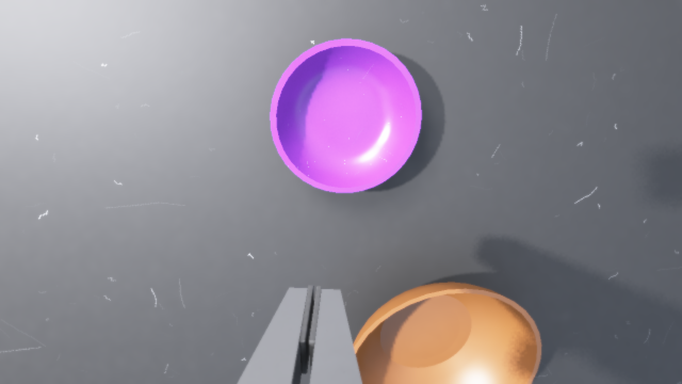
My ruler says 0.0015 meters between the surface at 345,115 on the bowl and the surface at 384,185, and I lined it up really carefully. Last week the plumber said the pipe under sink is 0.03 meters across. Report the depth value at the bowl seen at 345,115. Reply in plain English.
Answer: I'd say 0.191 meters.
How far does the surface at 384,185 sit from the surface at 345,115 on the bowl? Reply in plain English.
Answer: I think there's been a mix-up: it looks like 0.05 meters, not 0.0015 meters.
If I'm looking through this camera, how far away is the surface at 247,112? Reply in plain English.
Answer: About 0.19 meters from the camera.
